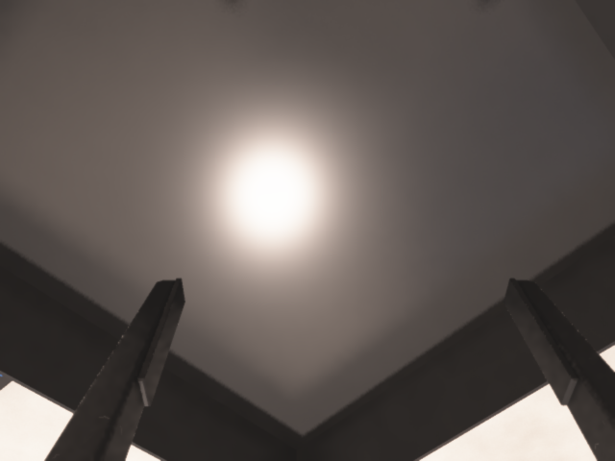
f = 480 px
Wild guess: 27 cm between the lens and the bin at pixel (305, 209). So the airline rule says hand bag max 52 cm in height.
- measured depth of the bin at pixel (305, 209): 22 cm.
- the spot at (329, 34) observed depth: 19 cm.
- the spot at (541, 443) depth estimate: 31 cm.
